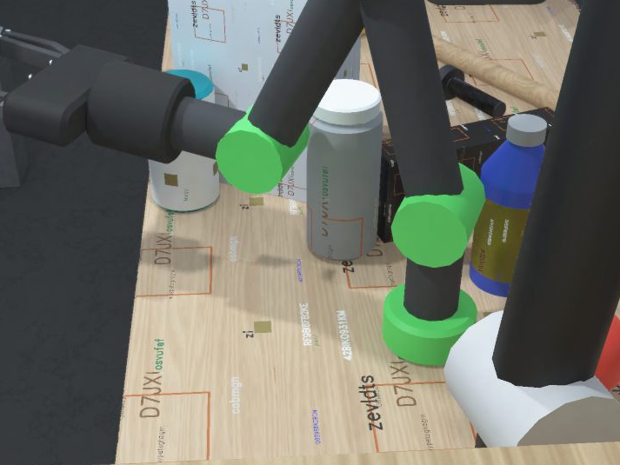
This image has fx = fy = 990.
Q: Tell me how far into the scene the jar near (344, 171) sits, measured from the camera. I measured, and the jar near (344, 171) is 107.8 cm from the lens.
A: The camera is 107.8 cm from the jar near (344, 171).
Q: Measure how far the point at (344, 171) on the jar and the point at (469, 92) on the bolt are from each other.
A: It comes to 43.7 cm.
